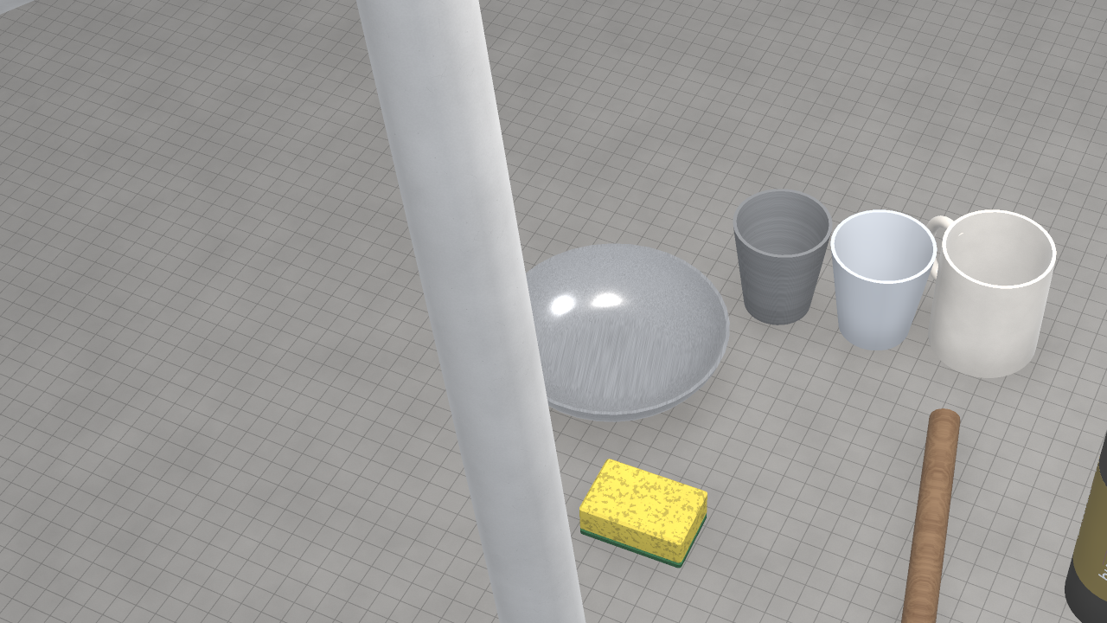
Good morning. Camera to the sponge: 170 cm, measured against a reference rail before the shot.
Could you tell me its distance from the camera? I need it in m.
1.7

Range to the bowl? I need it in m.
1.9

